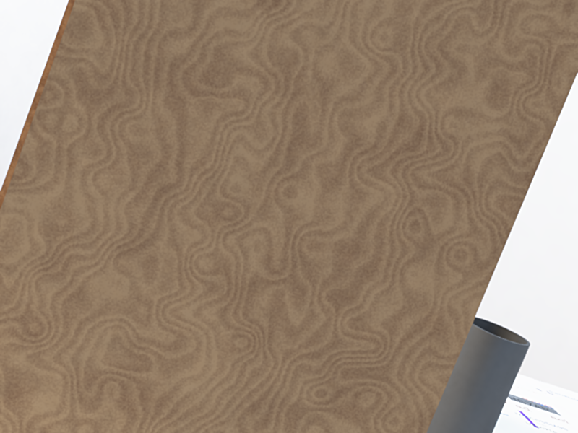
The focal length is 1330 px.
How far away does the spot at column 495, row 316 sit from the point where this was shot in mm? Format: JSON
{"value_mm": 5191}
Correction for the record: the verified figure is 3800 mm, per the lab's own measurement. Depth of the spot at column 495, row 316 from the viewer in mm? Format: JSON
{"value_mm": 3800}
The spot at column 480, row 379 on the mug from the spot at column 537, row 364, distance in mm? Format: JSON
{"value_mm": 2862}
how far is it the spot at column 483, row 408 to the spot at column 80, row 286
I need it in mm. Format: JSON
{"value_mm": 438}
